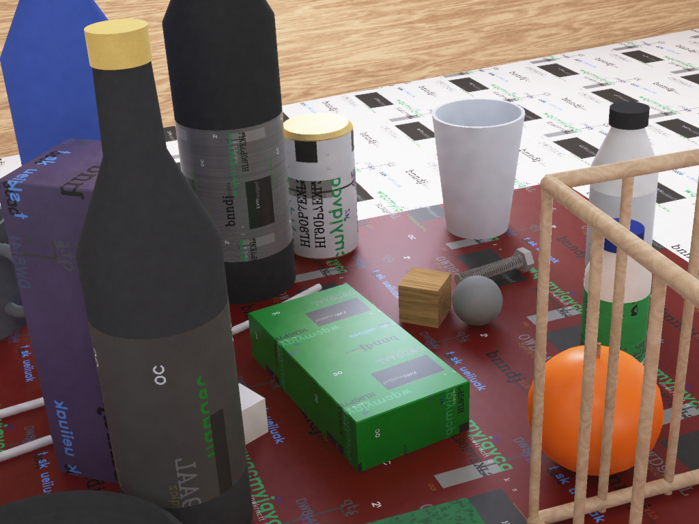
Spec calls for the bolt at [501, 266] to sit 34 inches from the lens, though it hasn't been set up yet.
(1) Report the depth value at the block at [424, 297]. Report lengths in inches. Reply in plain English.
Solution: The block at [424, 297] sits 31.4 inches from the camera.
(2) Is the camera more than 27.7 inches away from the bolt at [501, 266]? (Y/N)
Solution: Y
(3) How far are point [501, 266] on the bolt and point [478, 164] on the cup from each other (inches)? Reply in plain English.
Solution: Between point [501, 266] on the bolt and point [478, 164] on the cup, the distance is 3.9 inches.
